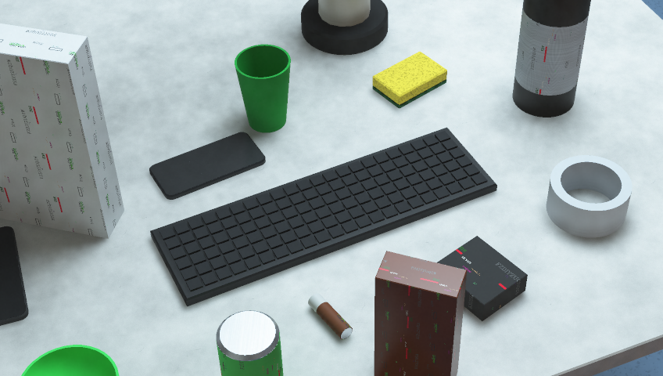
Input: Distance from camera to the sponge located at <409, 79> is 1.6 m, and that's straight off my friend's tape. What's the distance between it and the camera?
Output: 1.6 m
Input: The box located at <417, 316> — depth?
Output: 1.153 m
